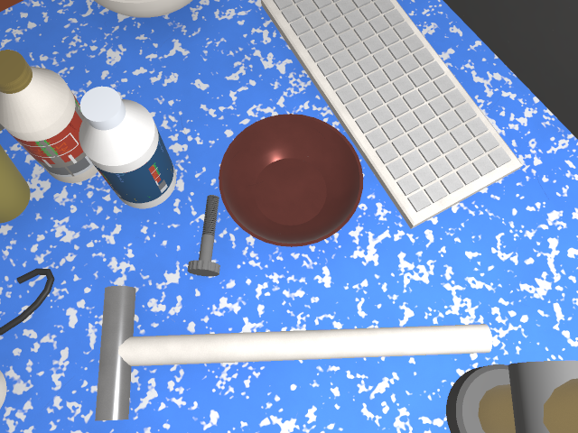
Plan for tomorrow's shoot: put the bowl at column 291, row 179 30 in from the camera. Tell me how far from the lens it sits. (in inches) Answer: 21 in
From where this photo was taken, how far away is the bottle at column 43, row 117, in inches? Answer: 17 in
